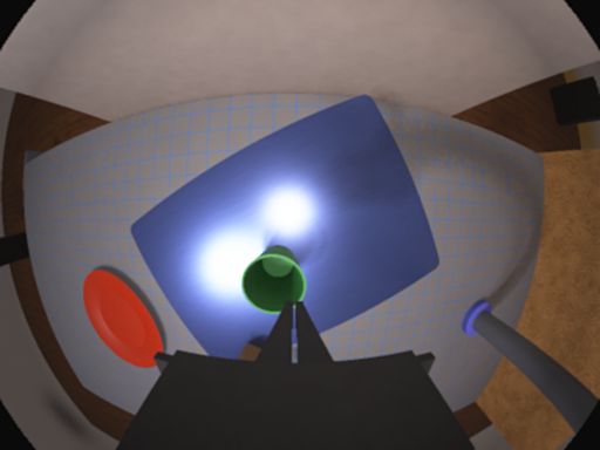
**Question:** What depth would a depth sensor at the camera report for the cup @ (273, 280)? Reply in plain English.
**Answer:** Looks like 30.8cm.

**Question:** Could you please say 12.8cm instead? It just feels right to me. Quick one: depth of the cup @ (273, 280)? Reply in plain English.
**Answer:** The depth is 30.8cm.

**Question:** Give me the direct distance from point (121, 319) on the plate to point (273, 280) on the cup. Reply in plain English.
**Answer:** Around 37.8cm.

